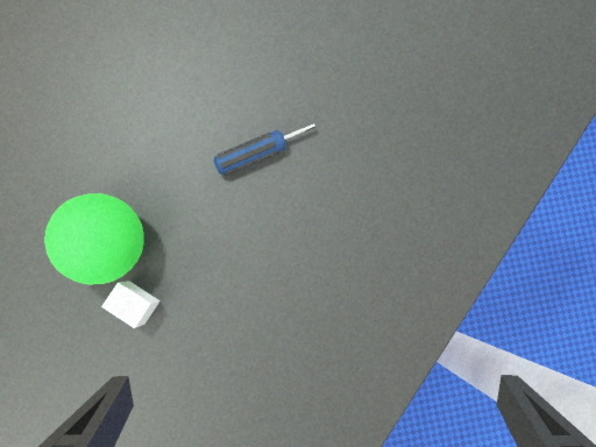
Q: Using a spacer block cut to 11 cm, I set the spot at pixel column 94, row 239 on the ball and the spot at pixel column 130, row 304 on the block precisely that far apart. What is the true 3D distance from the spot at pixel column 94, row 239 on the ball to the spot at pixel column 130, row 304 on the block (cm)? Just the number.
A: 11
